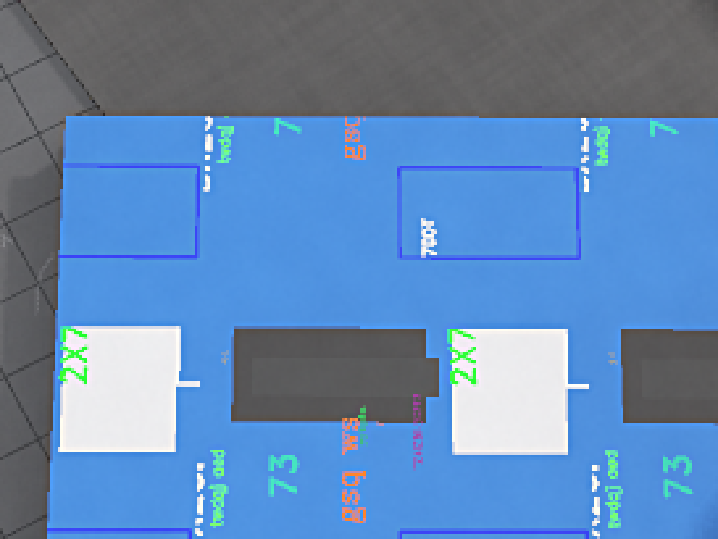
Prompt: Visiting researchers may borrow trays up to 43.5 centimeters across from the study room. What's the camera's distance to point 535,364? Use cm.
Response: approximately 65.5 centimeters

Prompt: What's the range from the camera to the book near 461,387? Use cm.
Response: approximately 65.3 centimeters

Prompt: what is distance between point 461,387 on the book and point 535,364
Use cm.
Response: approximately 2 centimeters

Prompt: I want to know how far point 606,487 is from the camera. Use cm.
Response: approximately 64.3 centimeters

